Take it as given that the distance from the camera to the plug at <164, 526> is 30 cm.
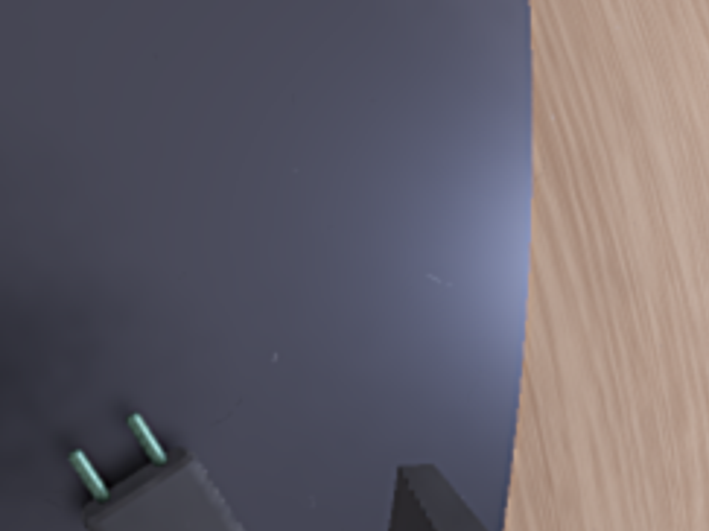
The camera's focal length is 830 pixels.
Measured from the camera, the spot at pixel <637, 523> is 44 cm away.
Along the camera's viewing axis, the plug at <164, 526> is 30 cm out.
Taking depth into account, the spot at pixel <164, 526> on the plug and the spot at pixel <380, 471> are 10.6 cm apart.
